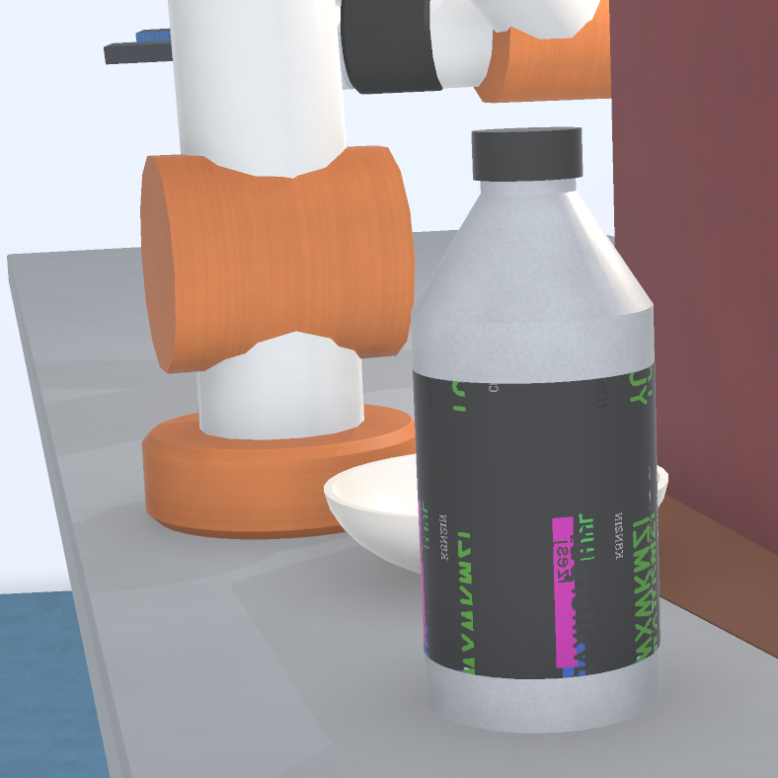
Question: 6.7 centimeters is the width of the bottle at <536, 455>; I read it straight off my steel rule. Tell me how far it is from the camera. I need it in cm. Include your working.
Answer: Actual size ≈ 6.7 cm (your figure)
Opposite edges: (415, 434), (656, 426)
Apparent size = √((656 - 415)² + (434 - 426)²) = 241 px
Focal length ≈ 1990 px
Distance = focal length × actual size / apparent size = 1990 × 6.7 / 241 = 55.3 cm
